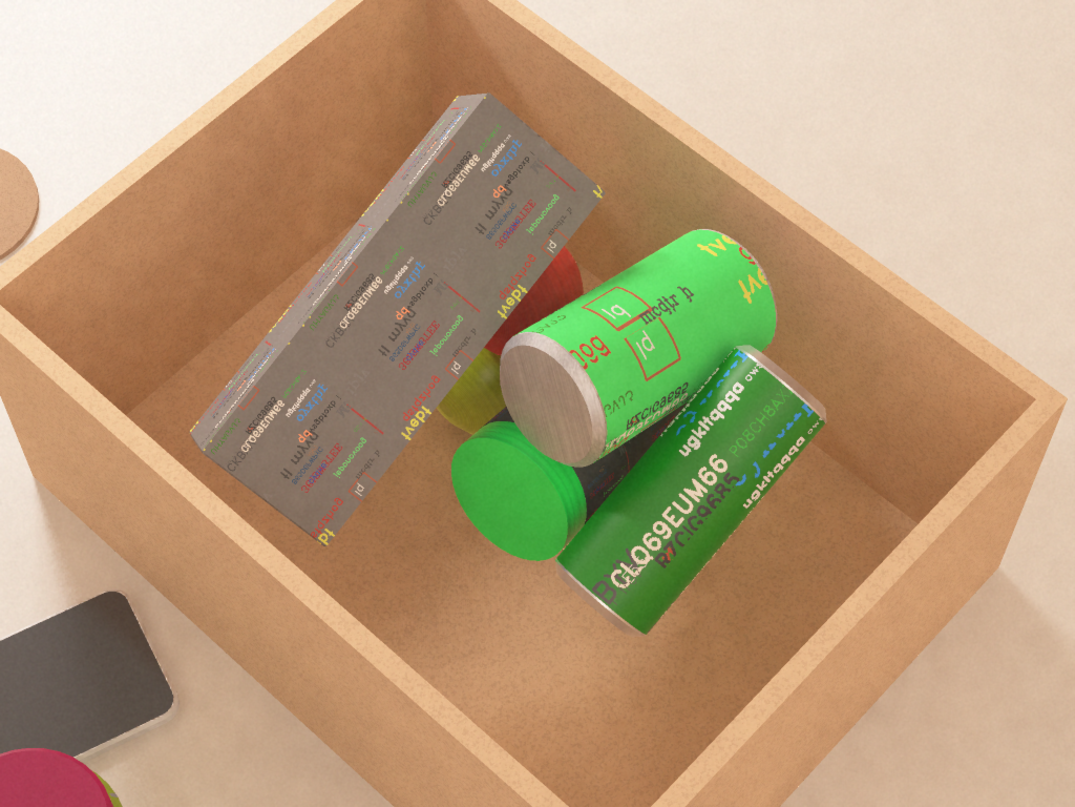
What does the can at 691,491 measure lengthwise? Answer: Looks like 5.2 inches.
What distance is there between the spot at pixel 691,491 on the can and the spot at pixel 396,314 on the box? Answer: They're about 6 inches apart.
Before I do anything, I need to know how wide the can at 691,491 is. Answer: Around 2.1 inches, I'd say.
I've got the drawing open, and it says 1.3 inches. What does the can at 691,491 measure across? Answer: Based on your figure, 1.3 inches.
